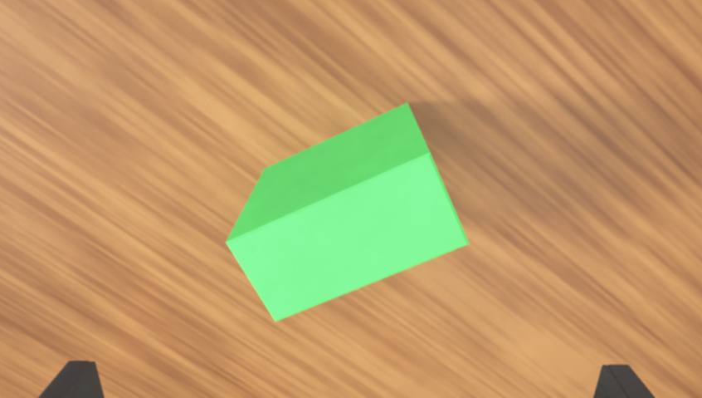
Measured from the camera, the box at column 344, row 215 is 0.166m away.
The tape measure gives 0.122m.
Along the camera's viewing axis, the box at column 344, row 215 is 0.122m out.
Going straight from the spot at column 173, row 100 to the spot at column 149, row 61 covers 0.014m.
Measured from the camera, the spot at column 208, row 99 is 0.17m away.
